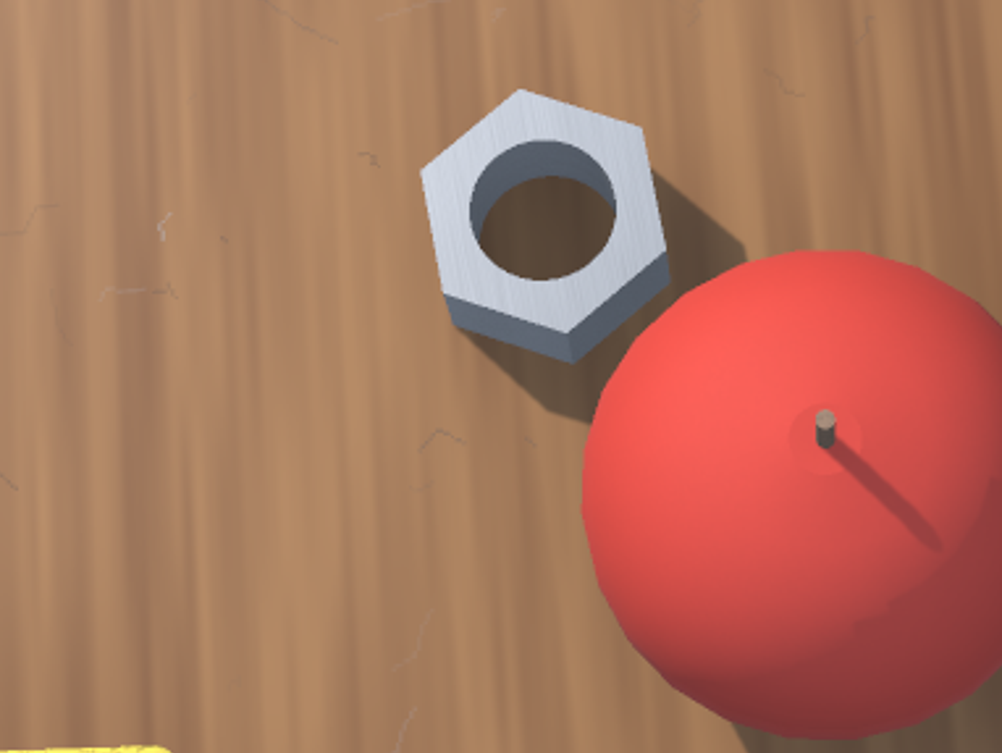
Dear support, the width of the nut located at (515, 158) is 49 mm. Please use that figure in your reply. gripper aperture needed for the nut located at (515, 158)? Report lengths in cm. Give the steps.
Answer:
Physical size ~ 4.9 cm (from the question)
There's nothing to calculate: the width is 4.9 cm.
